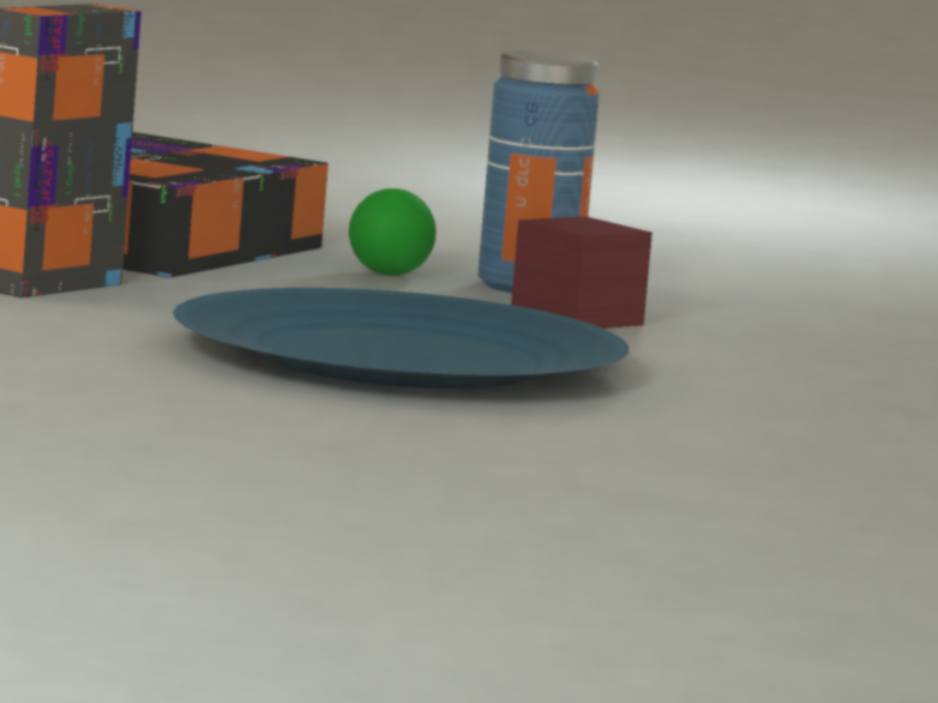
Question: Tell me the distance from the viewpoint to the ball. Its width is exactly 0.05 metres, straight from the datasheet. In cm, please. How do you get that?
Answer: Physical size = 5.0 cm, as given
Edges: (349, 232), (436, 232)
Size in pixels = 436 - 349 = 87 px
Focal length ~ 4420 px
Depth = focal length * physical size / size in pixels = 4420 * 5.0 / 87 = 254.0 cm
